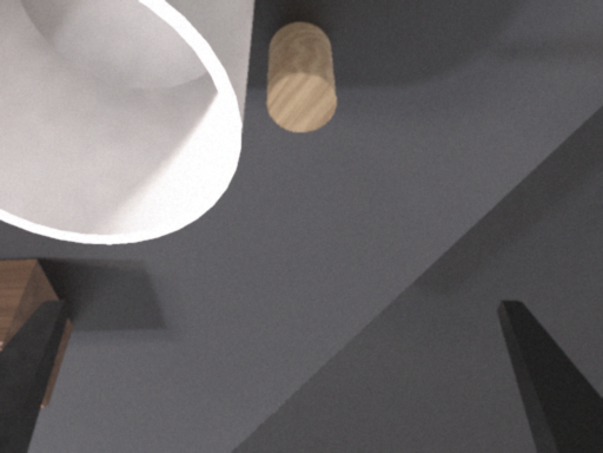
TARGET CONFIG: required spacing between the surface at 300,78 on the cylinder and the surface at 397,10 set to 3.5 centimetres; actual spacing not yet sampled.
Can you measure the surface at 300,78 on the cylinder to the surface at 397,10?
4.8 centimetres.
